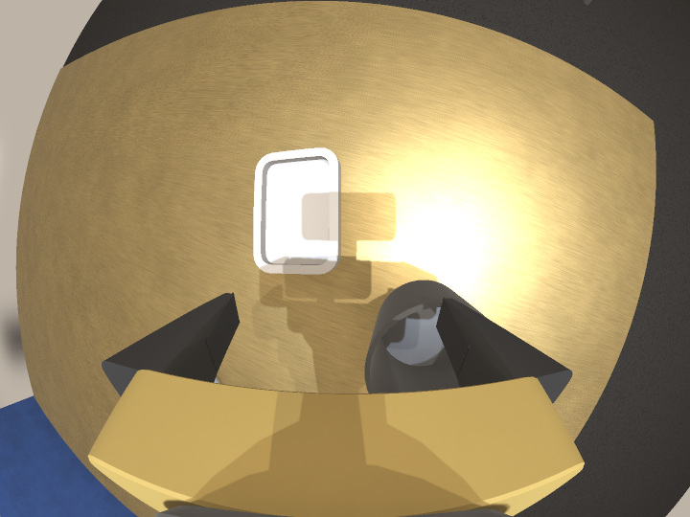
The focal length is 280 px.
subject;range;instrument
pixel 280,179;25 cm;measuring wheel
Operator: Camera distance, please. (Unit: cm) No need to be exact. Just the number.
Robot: 25
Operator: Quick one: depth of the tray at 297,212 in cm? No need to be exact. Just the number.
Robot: 25
